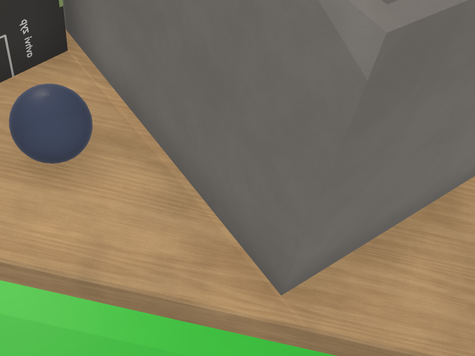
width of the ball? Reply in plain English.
I'd estimate 5.5 cm.
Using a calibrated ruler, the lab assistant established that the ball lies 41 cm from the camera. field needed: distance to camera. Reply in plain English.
It's 41 cm away.
